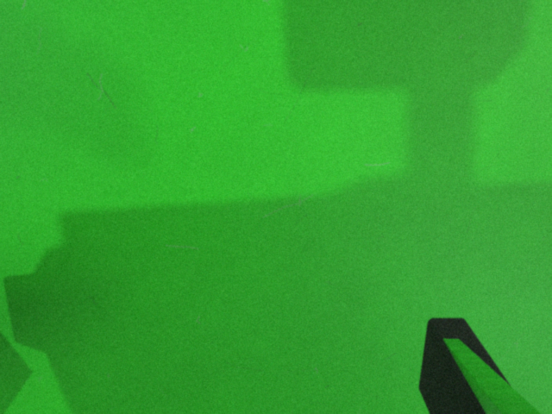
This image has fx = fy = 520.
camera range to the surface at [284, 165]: 0.13 metres.
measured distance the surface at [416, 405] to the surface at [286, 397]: 0.05 metres.
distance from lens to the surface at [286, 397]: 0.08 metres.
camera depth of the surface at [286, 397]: 0.08 metres.
